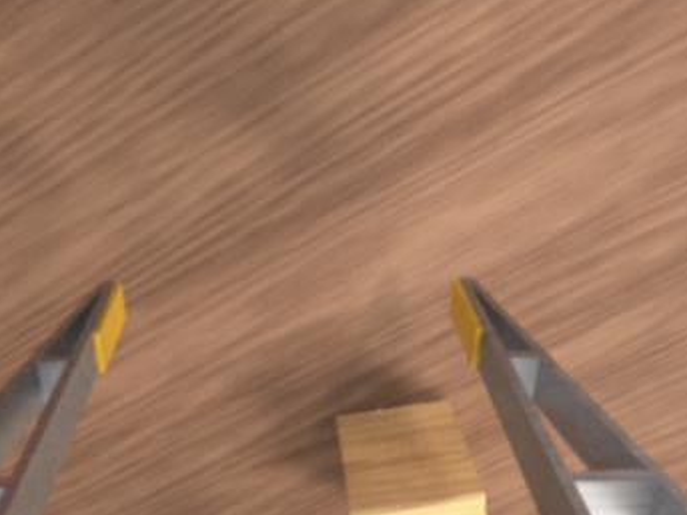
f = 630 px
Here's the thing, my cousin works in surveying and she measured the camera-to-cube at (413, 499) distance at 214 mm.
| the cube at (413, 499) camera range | 214 mm |
